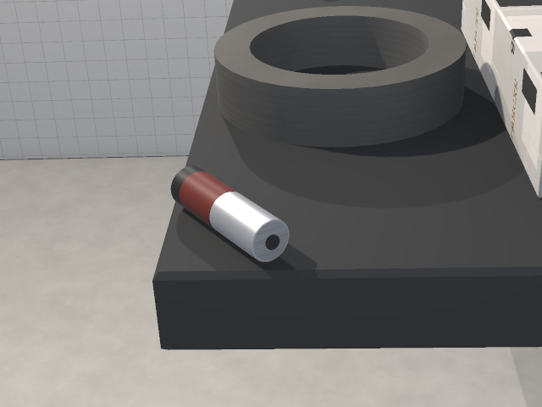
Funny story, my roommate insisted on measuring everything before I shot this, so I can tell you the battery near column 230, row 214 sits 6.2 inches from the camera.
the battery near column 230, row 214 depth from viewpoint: 6.2 inches
